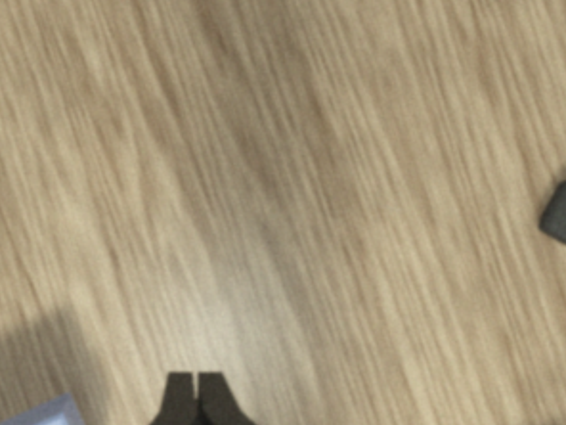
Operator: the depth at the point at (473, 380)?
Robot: I'd estimate 0.354 m.
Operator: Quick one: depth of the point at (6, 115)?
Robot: 0.319 m.
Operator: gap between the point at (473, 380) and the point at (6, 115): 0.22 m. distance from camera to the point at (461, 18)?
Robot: Depth: 0.352 m.
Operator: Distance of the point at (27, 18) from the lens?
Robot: The depth is 0.315 m.
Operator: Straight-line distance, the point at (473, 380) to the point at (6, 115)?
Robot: It's 0.22 m.
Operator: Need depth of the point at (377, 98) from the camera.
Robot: 0.343 m from the camera.
